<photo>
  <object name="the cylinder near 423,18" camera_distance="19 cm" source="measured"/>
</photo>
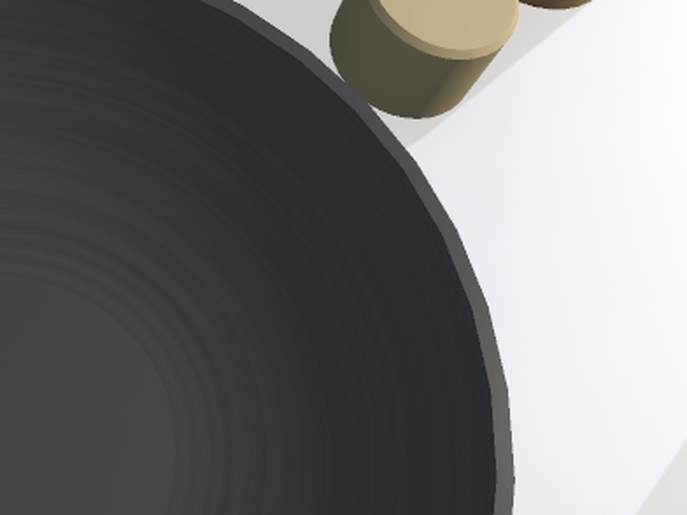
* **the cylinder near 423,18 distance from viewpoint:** 19 cm
